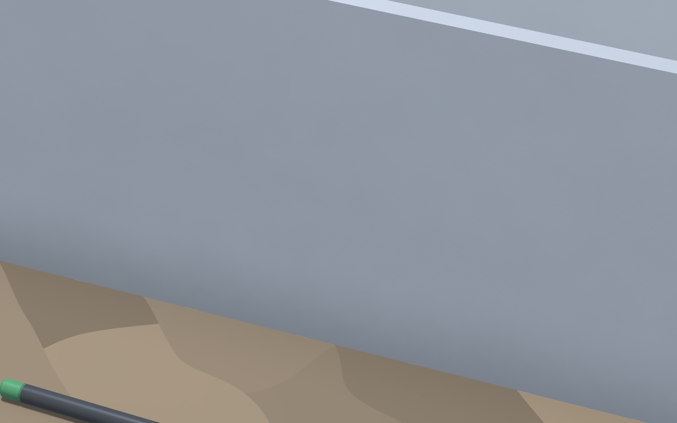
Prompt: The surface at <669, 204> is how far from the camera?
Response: Roughly 1.22 m.

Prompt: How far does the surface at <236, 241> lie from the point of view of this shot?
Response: Its depth is about 1.32 m.

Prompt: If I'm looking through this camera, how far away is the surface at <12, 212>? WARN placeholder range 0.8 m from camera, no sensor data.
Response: About 1.36 m.

